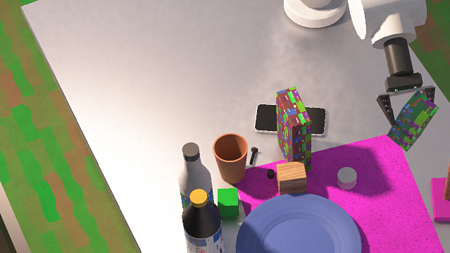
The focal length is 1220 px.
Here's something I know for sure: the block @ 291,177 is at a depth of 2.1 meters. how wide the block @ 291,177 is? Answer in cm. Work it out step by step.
Depth ≈ 210.0 cm (your figure)
Endpoints: (277, 179), (305, 176)
Apparent span = √((305 - 277)² + (179 - 176)²) = 28 px
Real span = depth × apparent span / focal length = 210.0 × 28 / 1220 = 4.8 cm
